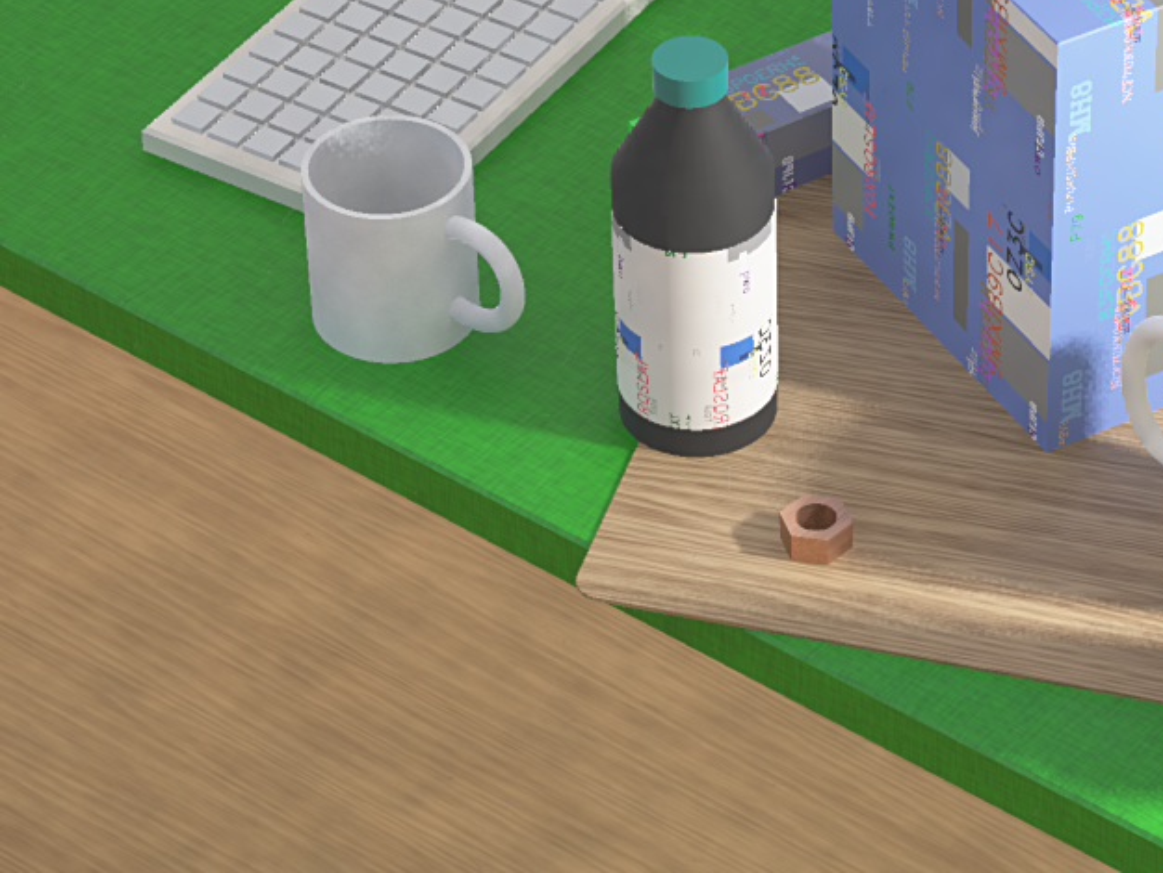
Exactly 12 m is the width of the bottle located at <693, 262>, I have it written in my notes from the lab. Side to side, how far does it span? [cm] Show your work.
12 m can't be right, so I'll go by the picture.
Depth ≈ 225.2 cm
Edges: (614, 248), (776, 243)
Size in pixels = √((776 − 614)² + (248 − 243)²) = 162 px
Focal length ≈ 5660 px
True size = depth × size in pixels / focal length = 225.2 × 162 / 5660 = 6.4 cm
